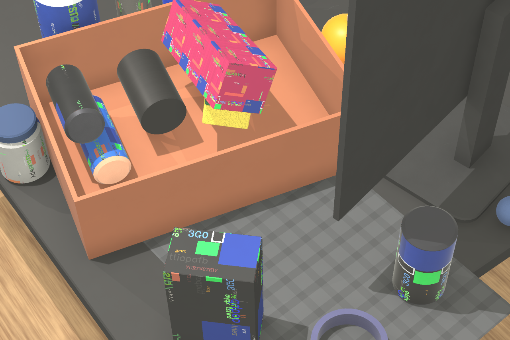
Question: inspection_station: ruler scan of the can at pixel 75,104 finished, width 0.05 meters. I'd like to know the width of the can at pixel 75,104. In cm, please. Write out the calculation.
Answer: Physical size = 5.0 cm (given)
There's nothing to calculate: the width is 5.0 cm.
